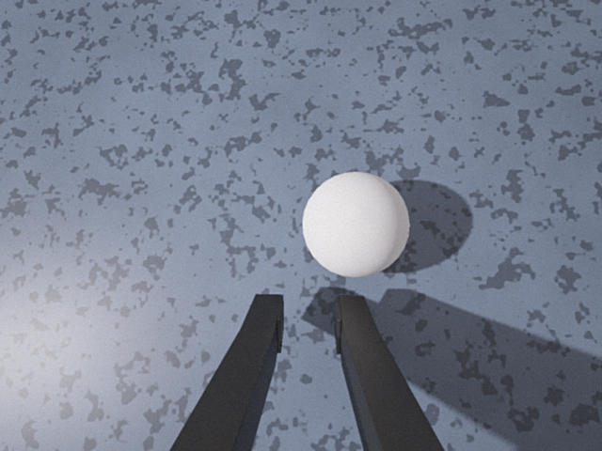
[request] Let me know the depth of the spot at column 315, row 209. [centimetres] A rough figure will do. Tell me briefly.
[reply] Measured from the camera, the spot at column 315, row 209 is 14 centimeters away.
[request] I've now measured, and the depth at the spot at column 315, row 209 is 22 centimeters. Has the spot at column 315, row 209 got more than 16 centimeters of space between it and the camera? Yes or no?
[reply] Yes.
